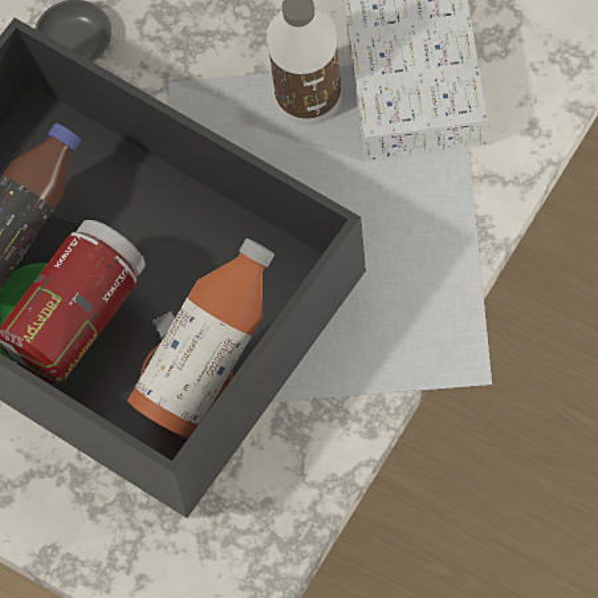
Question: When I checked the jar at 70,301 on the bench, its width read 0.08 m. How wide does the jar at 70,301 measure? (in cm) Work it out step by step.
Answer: True size ≈ 8.0 cm (as stated)
There's nothing to calculate: the width is 8.0 cm.
